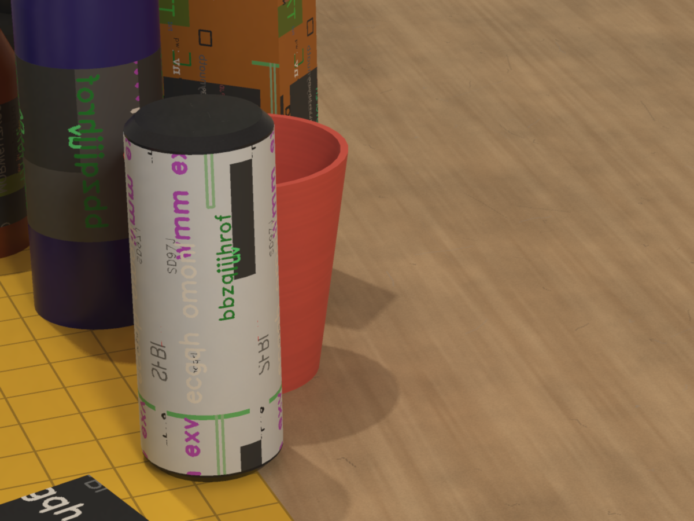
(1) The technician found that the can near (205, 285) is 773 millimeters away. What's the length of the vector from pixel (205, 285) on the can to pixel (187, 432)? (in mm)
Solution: 59
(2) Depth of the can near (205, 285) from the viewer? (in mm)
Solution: 773
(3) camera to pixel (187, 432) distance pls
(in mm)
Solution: 797
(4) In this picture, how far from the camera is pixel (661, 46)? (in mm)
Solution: 1278
